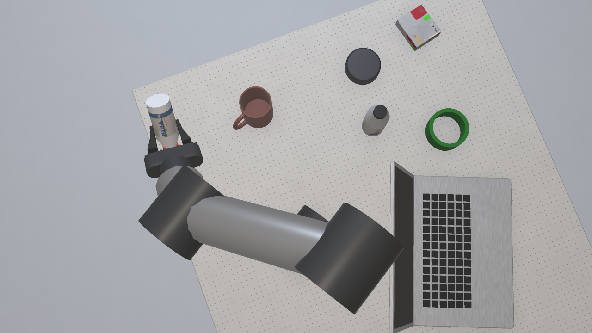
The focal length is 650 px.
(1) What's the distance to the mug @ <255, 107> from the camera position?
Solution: About 158.1 cm
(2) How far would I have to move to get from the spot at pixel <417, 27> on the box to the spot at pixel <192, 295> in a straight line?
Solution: About 131.5 cm
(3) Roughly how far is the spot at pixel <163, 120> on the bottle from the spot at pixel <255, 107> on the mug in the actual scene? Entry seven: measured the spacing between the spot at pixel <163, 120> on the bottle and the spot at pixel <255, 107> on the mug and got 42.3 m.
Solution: Roughly 42.3 cm. The 42.3 m figure must have the wrong number or unit.
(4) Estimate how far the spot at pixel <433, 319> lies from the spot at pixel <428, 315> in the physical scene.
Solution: About 1.4 cm
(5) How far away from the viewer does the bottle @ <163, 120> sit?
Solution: About 118.8 cm
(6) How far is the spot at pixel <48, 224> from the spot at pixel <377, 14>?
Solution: About 149.2 cm
